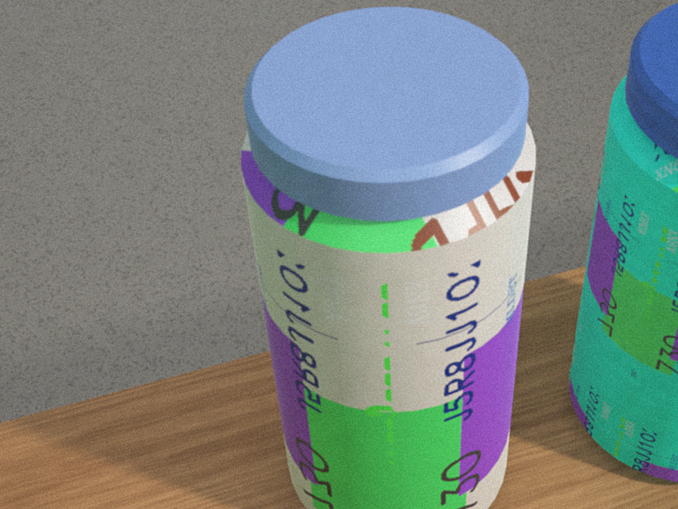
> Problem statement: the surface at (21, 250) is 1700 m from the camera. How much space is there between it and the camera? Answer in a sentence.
I think there's been a mix-up: it looks like 1747 millimetres, not 1700 m.
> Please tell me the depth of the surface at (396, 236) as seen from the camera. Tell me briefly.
234 millimetres.
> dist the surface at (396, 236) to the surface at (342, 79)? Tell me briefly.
Approximately 40 millimetres.
